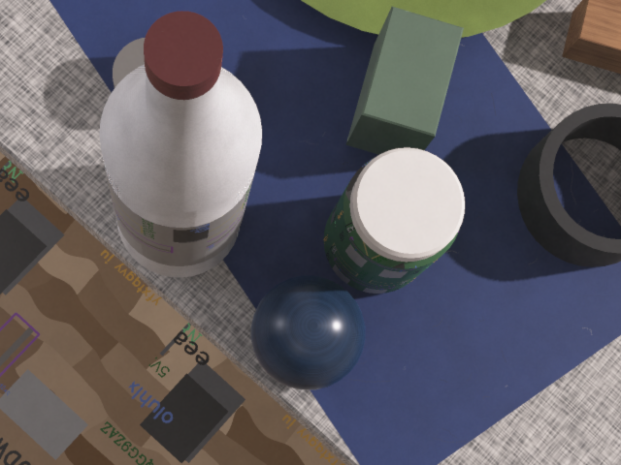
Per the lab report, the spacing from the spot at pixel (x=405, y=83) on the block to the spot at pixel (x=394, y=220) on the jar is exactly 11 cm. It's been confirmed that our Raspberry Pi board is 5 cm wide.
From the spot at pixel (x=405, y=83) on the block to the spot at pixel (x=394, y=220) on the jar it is 11 cm.
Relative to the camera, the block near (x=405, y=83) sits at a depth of 75 cm.
